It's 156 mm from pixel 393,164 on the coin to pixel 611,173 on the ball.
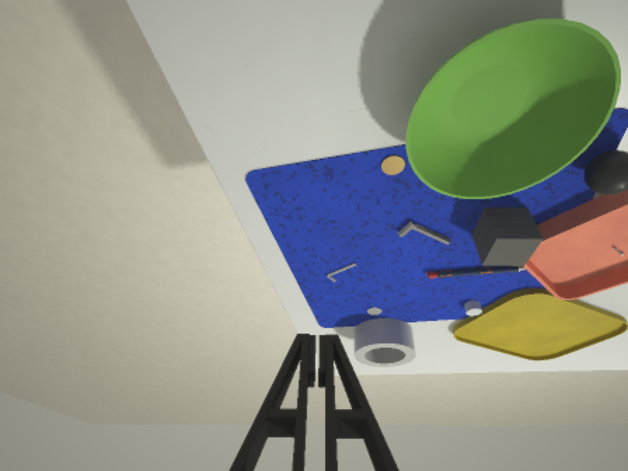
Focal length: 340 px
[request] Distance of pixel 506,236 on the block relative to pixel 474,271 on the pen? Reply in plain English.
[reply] Straight-line distance, pixel 474,271 on the pen to pixel 506,236 on the block: 98 mm.
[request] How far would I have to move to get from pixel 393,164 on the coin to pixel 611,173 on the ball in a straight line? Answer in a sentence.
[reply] In the real scene, pixel 393,164 on the coin and pixel 611,173 on the ball are separated by 156 mm, point to point.
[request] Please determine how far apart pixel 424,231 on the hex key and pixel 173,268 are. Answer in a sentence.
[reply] As the crow flies, pixel 424,231 on the hex key to pixel 173,268 is 1336 mm.
